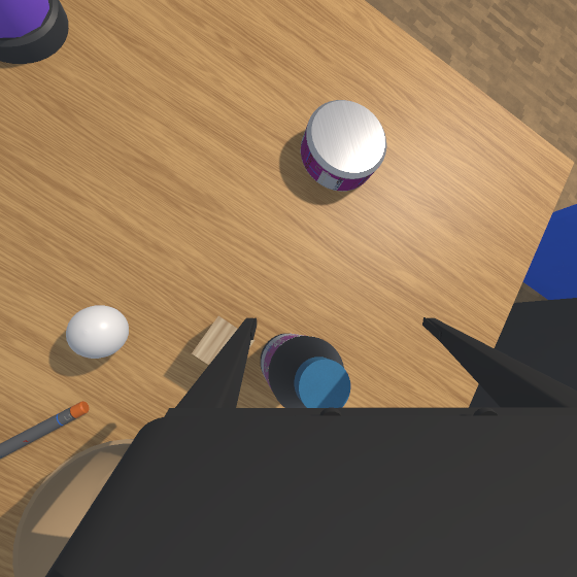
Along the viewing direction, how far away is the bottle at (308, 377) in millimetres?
158mm.
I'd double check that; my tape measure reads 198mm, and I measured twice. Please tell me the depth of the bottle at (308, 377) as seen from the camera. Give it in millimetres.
198mm.
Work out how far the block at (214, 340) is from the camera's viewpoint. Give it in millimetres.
294mm.
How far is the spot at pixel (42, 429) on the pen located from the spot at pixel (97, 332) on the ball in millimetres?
119mm.
